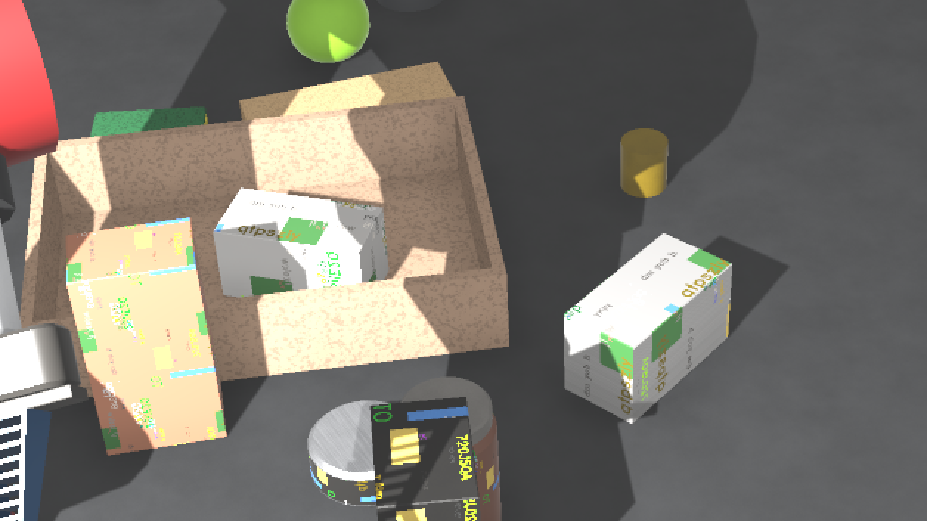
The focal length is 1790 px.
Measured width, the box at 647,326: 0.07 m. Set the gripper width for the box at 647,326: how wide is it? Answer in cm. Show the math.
Real span ≈ 7.0 cm (given)
So the width is 7.0 cm.
